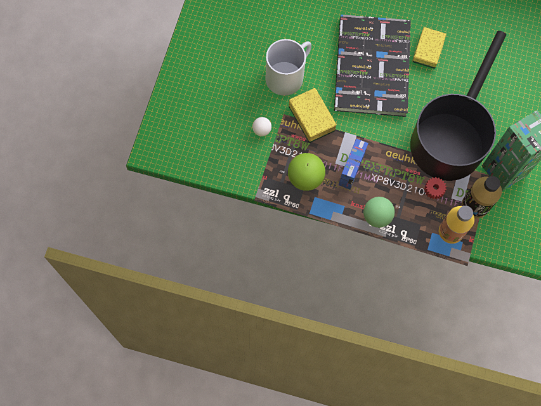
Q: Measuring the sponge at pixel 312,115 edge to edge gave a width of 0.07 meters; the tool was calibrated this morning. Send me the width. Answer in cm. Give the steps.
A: Actual size ≈ 7.0 cm (from the question)
No estimate is needed, so the answer is 7.0 cm.
